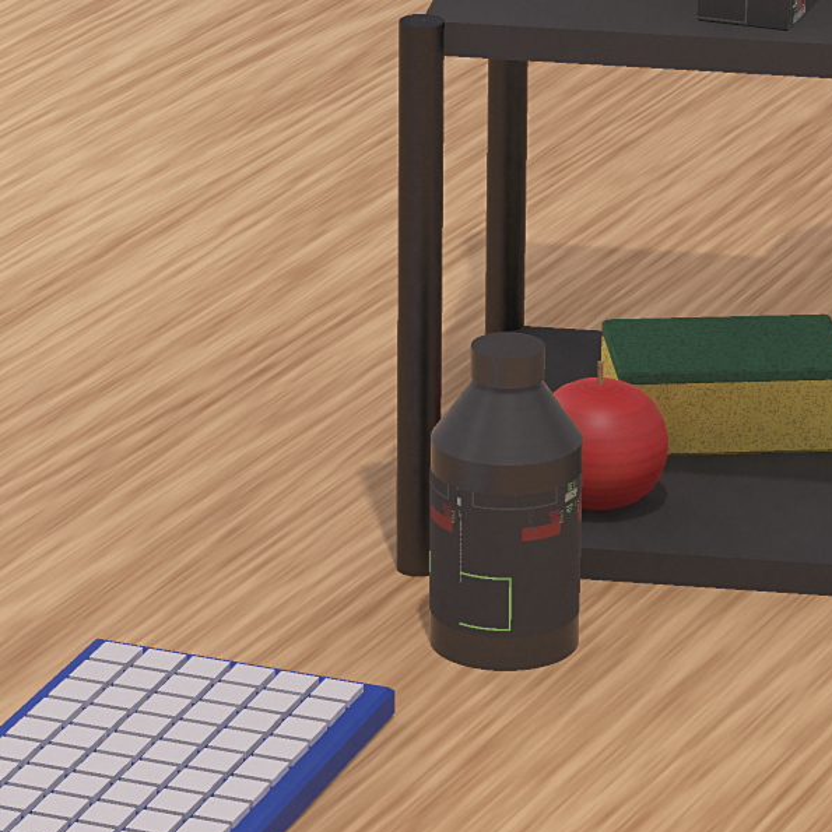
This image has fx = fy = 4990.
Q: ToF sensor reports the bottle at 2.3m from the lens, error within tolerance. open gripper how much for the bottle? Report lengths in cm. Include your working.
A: Depth: about 230.0 cm, as given
Edges: (431, 499), (581, 502)
Span in pixels = sqrt((581 - 431)^2 + (502 - 499)^2) = 150 px
Real span = depth * span in pixels / focal length = 230.0 * 150 / 4990 = 6.9 cm
